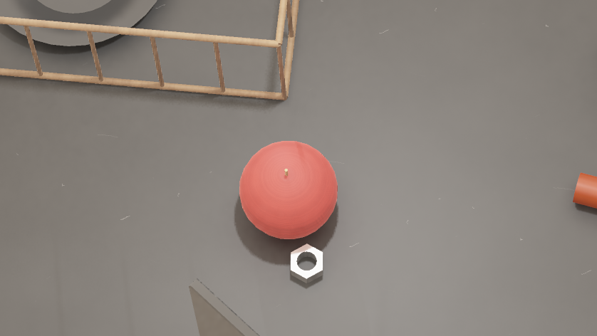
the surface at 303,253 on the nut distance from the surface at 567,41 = 0.29 m
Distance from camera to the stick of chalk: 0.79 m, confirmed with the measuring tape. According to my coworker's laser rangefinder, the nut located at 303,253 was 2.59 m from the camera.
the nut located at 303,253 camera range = 2.59 m
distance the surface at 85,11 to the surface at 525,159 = 0.39 m
